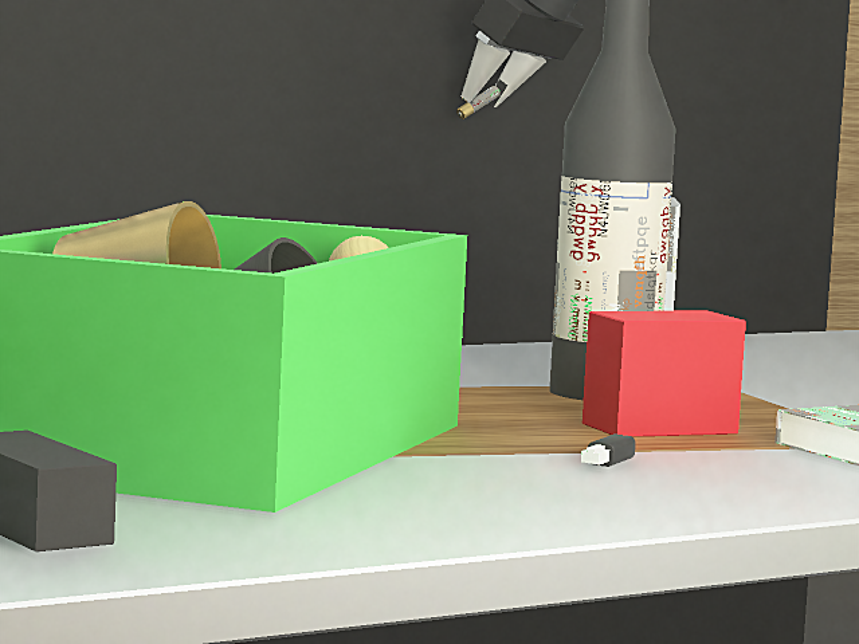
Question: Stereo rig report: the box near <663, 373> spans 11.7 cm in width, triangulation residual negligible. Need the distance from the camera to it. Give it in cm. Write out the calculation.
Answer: Physical size: about 11.7 cm (from the question)
Endpoints: (585, 374), (741, 374)
Apparent size = 741 - 585 = 156 px
Focal length: about 2330 px
Distance = focal length * physical size / apparent size = 2330 * 11.7 / 156 = 174.8 cm
